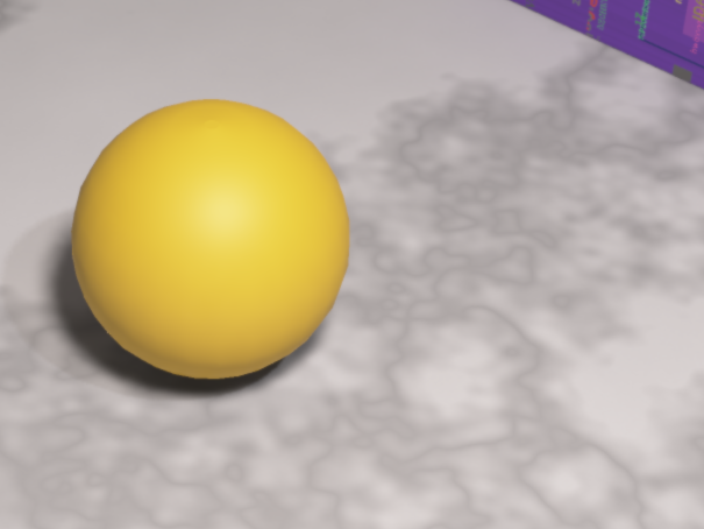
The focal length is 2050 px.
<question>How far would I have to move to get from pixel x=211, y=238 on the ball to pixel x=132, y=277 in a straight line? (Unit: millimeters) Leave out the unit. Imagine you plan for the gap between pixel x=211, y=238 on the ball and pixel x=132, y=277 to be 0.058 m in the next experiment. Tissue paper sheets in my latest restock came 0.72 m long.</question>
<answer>21</answer>
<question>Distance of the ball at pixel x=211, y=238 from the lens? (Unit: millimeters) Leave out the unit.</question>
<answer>457</answer>
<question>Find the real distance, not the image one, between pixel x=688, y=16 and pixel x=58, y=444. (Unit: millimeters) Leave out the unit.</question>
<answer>234</answer>
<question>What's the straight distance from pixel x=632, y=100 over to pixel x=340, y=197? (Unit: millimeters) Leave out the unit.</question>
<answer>150</answer>
